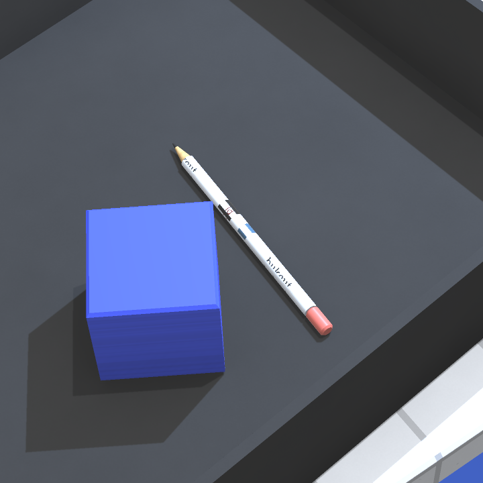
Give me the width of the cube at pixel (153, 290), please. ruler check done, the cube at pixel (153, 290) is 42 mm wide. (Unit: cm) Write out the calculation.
Actual span = 4.2 cm (as stated)
So the width is 4.2 cm.
